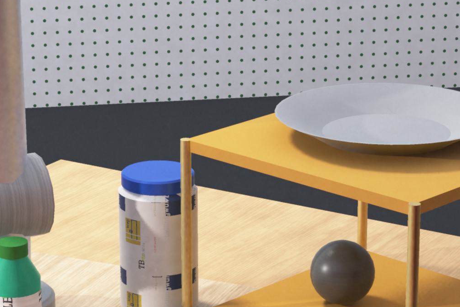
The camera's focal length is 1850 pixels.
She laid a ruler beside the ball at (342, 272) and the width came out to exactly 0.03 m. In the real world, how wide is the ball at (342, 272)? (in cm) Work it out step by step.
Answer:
Actual size = 3.0 cm, as given
No estimate is needed, so the answer is 3.0 cm.
